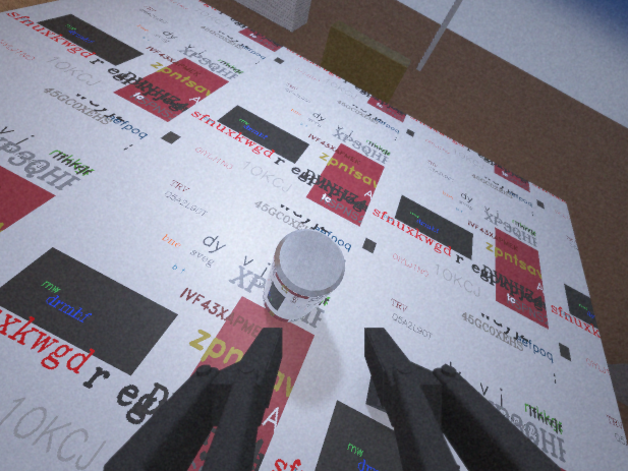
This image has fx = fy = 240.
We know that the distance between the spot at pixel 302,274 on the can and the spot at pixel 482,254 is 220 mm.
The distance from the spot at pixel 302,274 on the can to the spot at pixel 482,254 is 220 mm.
